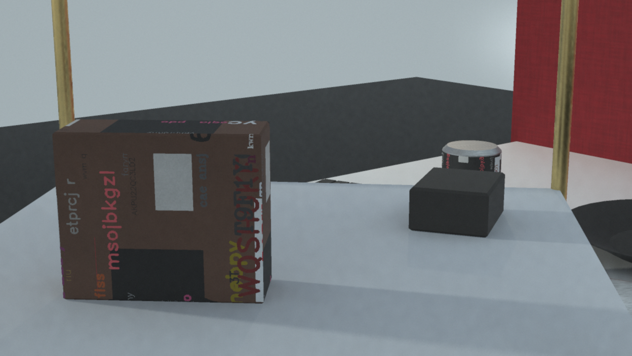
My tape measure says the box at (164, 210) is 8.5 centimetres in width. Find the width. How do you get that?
Actual size = 8.5 cm (from the question)
Answer: 8.5 cm
